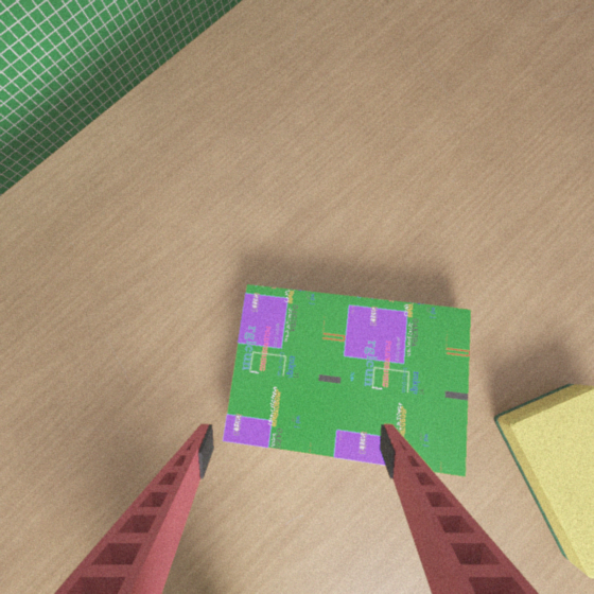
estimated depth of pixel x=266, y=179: 0.311 m
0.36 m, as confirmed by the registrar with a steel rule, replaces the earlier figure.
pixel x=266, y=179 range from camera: 0.36 m
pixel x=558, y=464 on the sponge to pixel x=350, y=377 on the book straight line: 0.176 m
